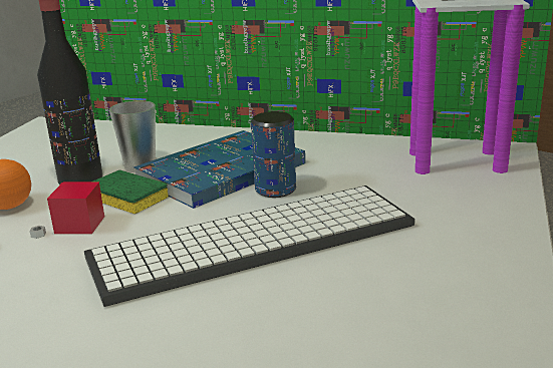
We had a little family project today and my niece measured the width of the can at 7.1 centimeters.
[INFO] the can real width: 7.1 centimeters
